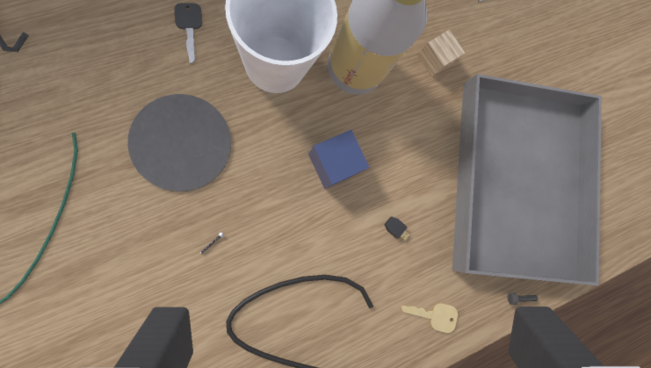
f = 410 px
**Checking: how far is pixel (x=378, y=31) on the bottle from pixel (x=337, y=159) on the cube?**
11.1 cm

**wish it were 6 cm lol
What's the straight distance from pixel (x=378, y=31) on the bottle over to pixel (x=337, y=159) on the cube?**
11.1 cm

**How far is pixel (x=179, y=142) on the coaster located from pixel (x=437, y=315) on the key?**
28.9 cm

